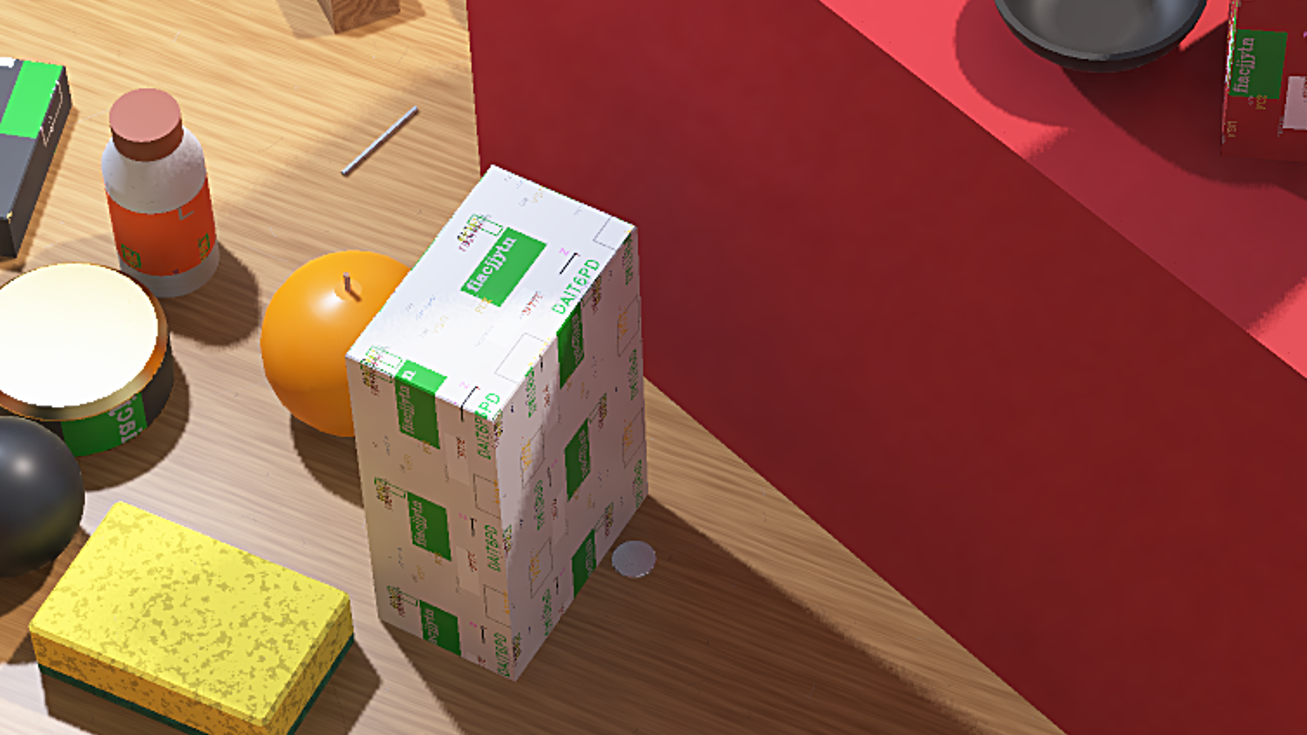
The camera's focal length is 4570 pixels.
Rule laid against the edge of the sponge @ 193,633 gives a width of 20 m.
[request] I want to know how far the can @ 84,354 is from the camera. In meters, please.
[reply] ~1.93 m
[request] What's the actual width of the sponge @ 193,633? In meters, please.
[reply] 20 m can't be right. It looks like about 0.08 m.
